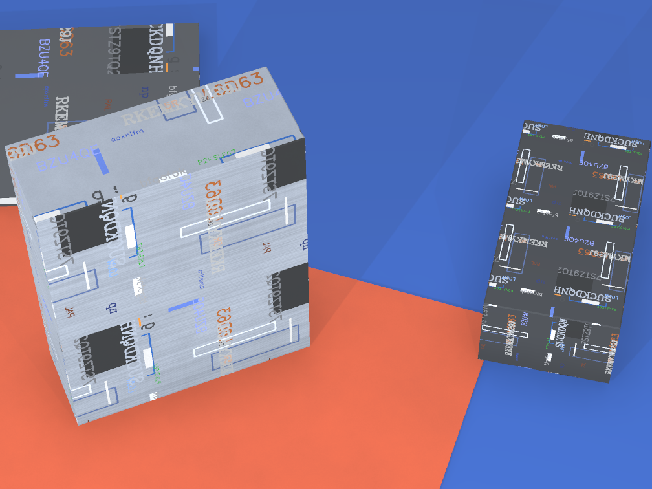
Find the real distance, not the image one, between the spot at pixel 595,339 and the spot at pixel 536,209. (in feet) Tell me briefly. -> That's roughly 0.3 feet.
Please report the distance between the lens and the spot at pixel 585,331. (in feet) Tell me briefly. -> 4 feet from the camera.
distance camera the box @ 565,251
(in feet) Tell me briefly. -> 4.1 feet from the camera.
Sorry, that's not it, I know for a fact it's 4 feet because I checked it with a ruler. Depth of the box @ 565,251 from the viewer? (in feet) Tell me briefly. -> It's 4 feet away.
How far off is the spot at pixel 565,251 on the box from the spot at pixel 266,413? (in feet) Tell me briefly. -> Straight line: 0.7 feet.
